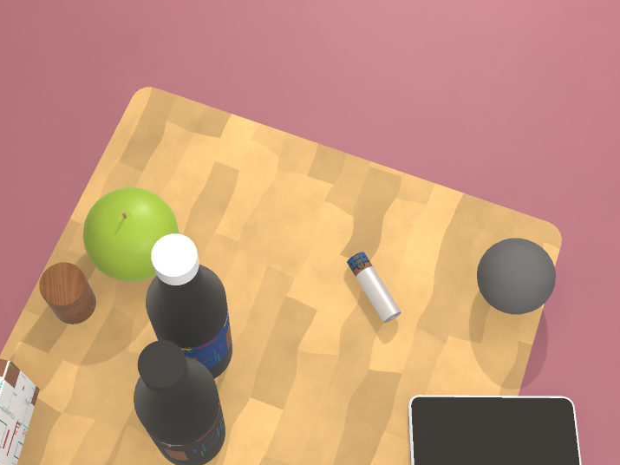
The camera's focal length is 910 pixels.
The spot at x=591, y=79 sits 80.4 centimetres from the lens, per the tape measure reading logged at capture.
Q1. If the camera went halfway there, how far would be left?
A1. 40.2 centimetres

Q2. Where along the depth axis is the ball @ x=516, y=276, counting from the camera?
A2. ~67.1 centimetres

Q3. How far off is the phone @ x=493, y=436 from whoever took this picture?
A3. ~67.3 centimetres

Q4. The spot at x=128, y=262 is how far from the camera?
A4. ~66.4 centimetres

